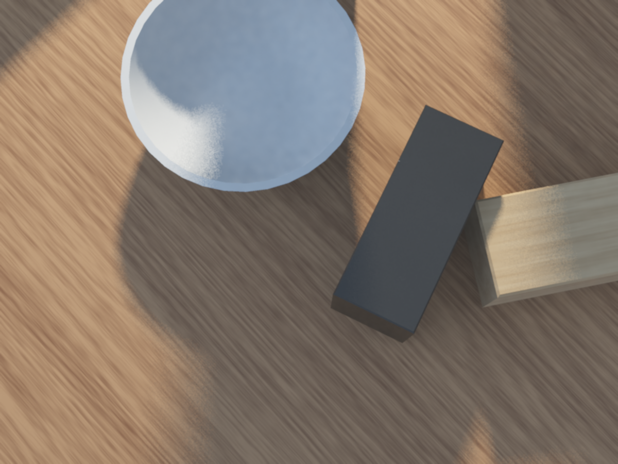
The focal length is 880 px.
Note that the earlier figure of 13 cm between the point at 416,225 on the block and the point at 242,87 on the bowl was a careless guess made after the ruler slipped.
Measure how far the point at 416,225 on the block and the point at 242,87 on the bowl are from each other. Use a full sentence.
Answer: Measured point to point, the point at 416,225 on the block and the point at 242,87 on the bowl are 10 cm apart.
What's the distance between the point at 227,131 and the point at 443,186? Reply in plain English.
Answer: Straight-line distance, the point at 227,131 to the point at 443,186: 9 cm.
